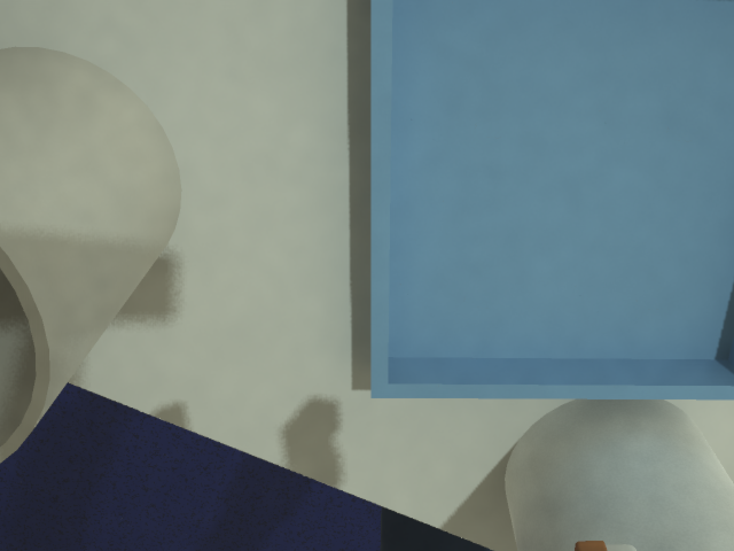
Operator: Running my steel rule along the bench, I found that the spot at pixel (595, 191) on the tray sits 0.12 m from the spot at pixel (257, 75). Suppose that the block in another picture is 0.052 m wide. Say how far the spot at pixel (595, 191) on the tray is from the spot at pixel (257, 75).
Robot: 0.12 m
